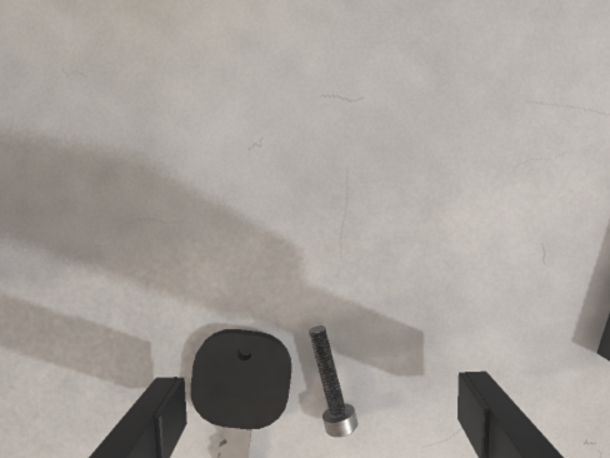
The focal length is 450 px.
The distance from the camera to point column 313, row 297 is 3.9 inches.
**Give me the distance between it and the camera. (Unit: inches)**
3.9 inches

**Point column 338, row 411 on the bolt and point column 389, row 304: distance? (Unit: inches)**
1 inch

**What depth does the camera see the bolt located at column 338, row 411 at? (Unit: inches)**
3.8 inches

